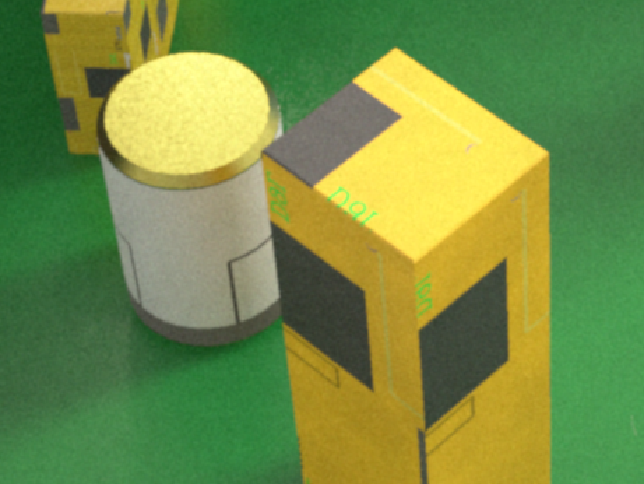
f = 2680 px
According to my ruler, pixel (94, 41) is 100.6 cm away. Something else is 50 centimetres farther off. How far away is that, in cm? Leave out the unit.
150.6
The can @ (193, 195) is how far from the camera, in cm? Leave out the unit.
92.2
